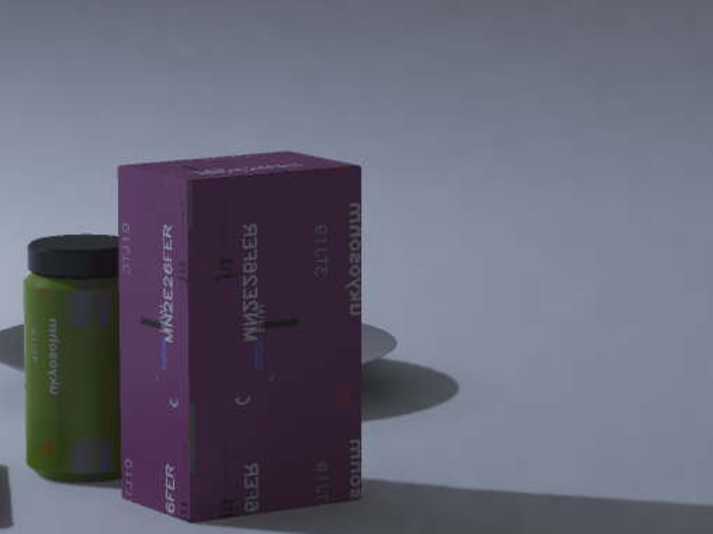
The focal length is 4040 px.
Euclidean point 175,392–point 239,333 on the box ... 4 centimeters
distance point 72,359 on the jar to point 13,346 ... 30 centimeters
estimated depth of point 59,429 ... 203 centimeters
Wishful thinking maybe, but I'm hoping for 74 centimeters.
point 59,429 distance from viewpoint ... 203 centimeters
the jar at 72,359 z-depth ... 202 centimeters
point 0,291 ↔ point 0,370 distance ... 28 centimeters
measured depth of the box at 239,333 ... 194 centimeters
